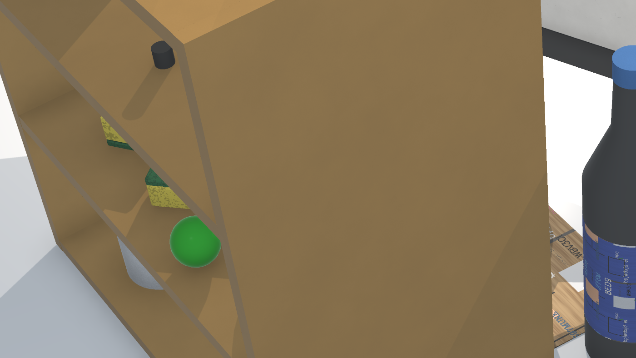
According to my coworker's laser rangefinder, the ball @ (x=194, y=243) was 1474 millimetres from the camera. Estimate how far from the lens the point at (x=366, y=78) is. ~1243 millimetres
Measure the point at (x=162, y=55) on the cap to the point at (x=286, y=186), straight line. ~233 millimetres
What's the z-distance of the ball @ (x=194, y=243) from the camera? 1474 millimetres
